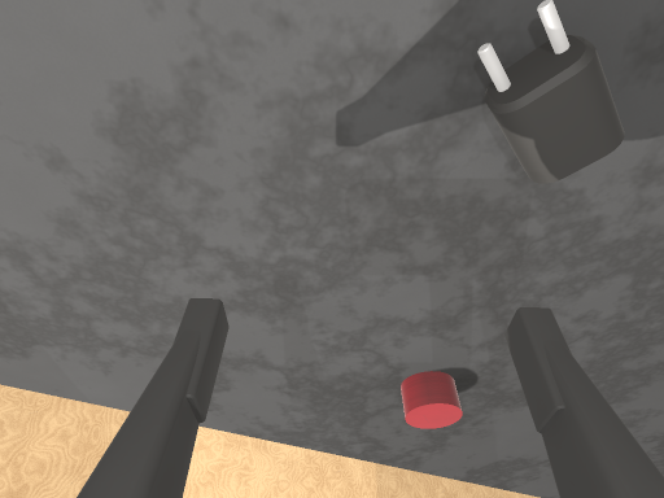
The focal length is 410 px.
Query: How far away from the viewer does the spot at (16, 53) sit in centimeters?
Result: 14 cm
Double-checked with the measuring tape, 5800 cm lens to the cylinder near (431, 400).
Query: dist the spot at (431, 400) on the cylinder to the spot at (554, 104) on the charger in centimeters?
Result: 20.2 cm
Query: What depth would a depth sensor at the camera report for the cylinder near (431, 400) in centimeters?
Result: I think there's been a mix-up: it looks like 27.1 cm, not 5800 cm.
